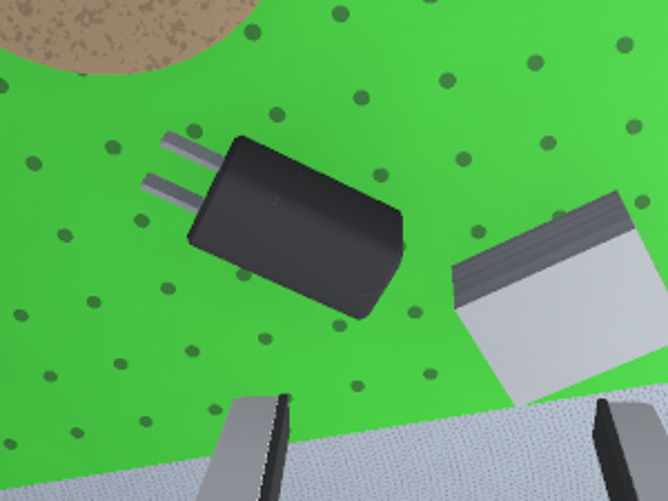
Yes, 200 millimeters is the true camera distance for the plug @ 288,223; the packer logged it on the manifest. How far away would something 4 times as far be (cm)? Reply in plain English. It works out to 80 cm.
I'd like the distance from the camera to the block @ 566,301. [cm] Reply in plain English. 21.3 cm from the camera.
